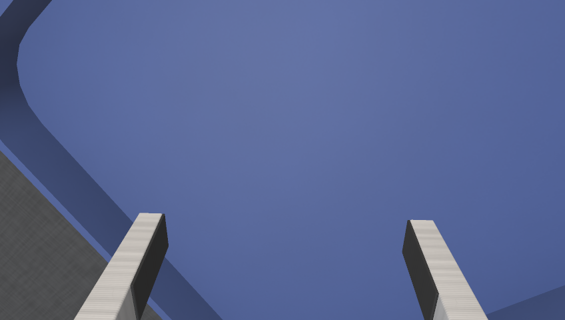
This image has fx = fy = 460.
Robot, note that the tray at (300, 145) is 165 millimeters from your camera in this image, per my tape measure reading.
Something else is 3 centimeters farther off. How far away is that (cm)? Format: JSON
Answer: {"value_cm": 19.5}
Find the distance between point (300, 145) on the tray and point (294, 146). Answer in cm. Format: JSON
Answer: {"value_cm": 0.2}
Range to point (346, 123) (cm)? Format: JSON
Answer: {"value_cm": 15.8}
